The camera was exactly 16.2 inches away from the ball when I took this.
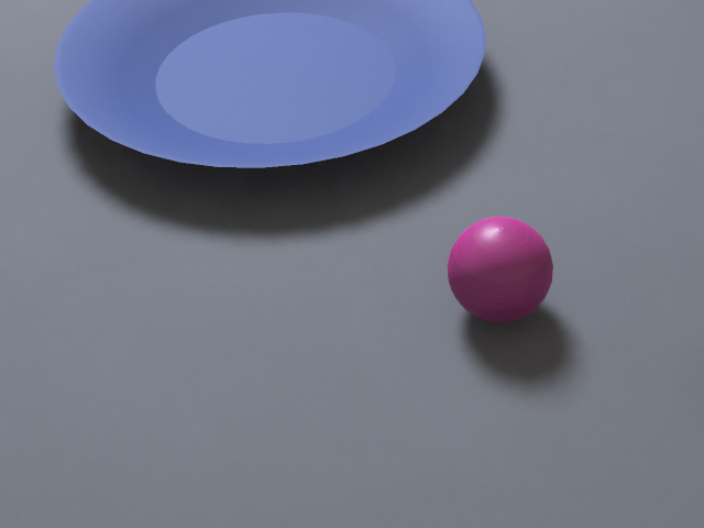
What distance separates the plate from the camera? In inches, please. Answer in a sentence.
The plate has a depth from the camera of 21.1 inches.
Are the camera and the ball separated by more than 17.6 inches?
No
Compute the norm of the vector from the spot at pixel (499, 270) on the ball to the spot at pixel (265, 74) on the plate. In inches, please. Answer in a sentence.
The Euclidean distance from the spot at pixel (499, 270) on the ball to the spot at pixel (265, 74) on the plate measures 6.6 inches.
